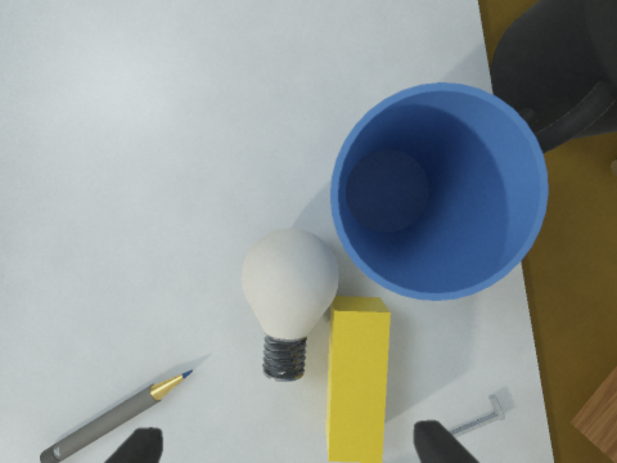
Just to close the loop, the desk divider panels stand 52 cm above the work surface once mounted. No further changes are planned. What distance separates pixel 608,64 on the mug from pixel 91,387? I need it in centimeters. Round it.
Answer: 34 cm
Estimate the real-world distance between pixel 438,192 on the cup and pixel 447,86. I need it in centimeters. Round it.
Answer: 10 cm
